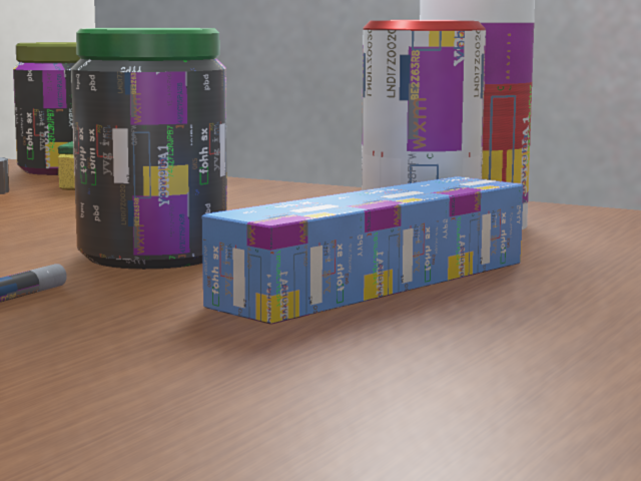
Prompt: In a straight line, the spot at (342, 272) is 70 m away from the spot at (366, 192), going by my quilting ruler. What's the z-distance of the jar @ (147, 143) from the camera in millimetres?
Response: 596 millimeters

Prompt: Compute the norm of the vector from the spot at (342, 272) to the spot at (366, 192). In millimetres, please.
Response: I think there's been a mix-up: it looks like 70 millimeters, not 70 m.

